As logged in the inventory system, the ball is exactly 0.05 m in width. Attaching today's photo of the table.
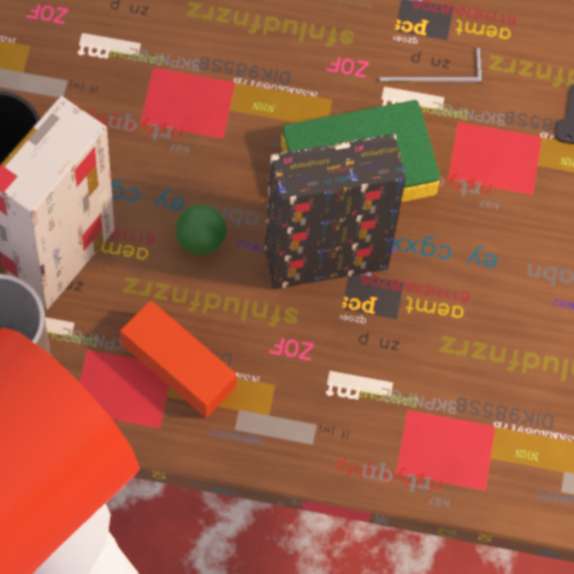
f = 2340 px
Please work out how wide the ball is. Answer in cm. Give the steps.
True size = 5.0 cm (as stated)
No estimate is needed, so the answer is 5.0 cm.
